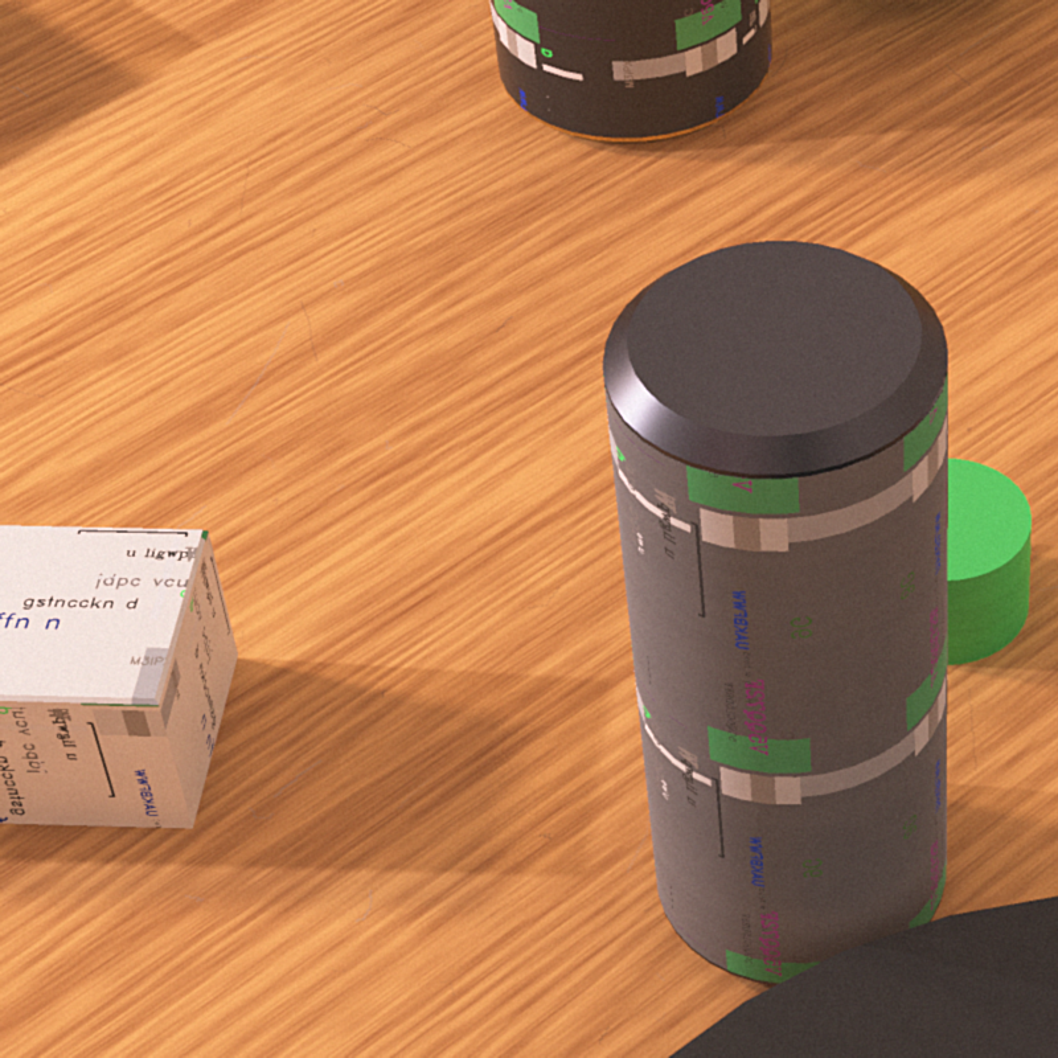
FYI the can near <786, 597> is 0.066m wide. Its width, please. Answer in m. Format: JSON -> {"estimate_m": 0.066}
